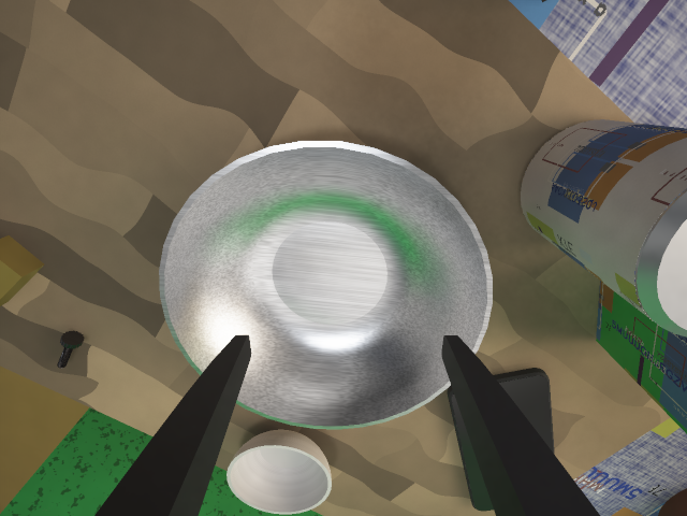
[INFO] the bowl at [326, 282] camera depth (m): 0.252
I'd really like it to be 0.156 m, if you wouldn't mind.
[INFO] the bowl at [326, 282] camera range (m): 0.252
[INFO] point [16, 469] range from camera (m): 1.294
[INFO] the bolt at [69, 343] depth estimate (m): 0.27
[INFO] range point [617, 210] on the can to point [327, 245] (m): 0.154
